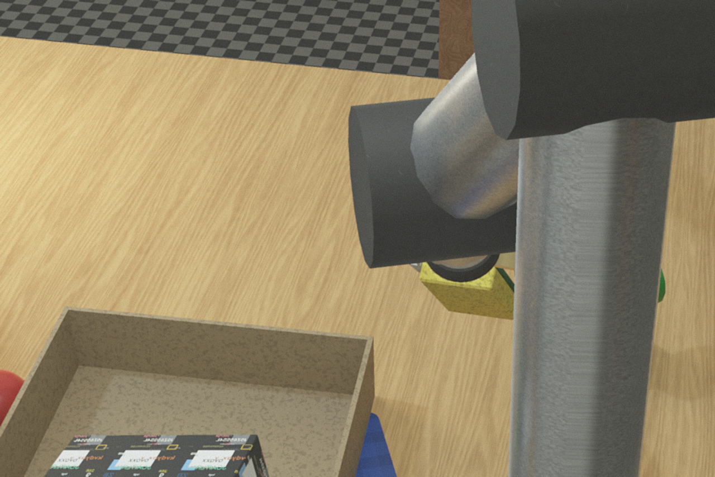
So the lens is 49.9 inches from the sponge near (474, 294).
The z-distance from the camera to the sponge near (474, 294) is 49.9 inches.
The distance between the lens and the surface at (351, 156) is 40.8 inches.
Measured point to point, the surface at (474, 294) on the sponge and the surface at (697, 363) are 13.7 inches apart.
